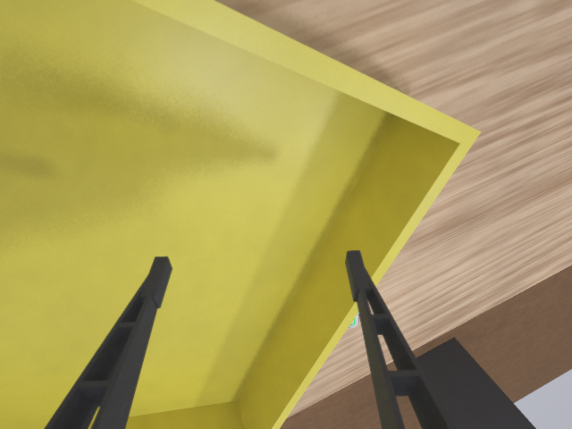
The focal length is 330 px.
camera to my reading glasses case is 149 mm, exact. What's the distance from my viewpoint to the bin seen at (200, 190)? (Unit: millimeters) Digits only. 168
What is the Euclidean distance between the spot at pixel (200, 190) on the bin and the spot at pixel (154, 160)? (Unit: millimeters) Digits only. 27
